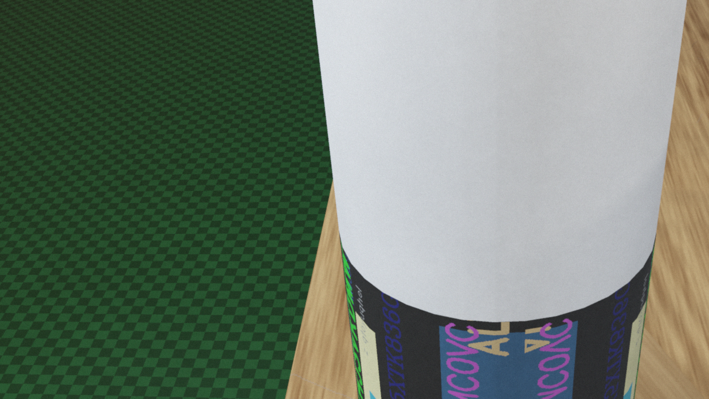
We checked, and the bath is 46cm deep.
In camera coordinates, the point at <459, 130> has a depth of 19.6cm.
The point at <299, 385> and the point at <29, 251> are 152.8cm apart.
